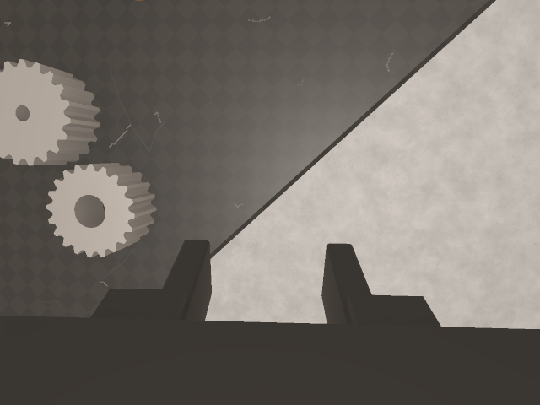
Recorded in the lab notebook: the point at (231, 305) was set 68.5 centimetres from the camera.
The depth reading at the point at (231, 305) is 68.5 centimetres.
